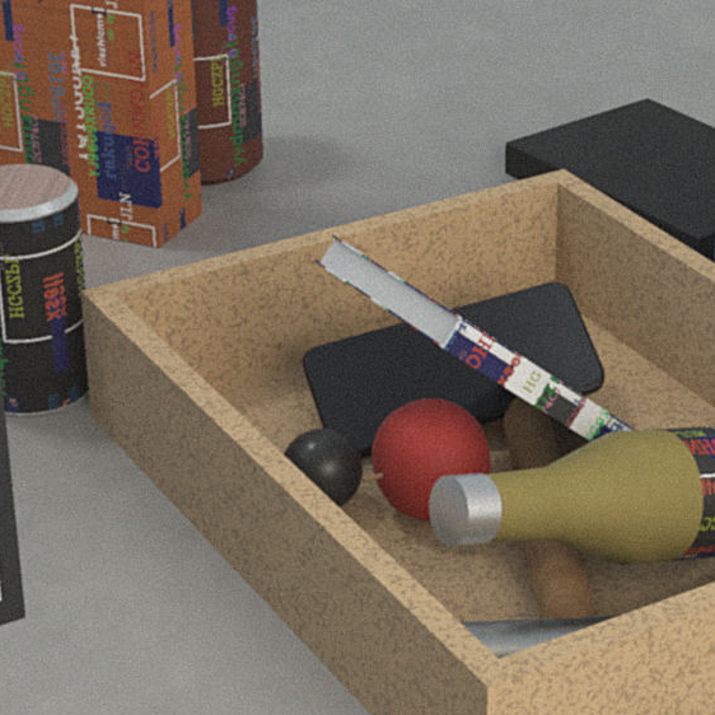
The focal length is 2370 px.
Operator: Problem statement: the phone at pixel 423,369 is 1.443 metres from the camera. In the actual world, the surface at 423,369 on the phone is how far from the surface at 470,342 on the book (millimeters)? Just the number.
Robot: 216
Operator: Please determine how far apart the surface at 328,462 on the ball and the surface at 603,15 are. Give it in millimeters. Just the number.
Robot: 868
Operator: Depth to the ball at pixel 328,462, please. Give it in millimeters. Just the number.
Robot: 1343
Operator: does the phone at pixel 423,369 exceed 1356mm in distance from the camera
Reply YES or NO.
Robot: YES
